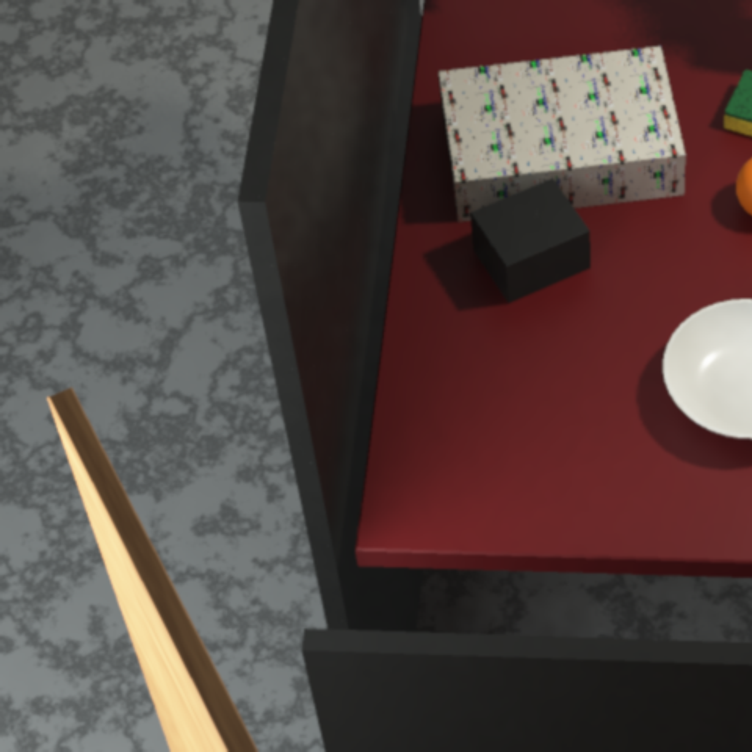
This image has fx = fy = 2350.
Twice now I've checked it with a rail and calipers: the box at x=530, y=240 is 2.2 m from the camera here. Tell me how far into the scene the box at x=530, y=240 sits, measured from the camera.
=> 2.2 m
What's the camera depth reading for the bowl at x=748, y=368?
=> Around 2.18 m
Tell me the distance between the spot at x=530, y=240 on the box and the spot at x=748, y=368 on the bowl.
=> Around 0.24 m
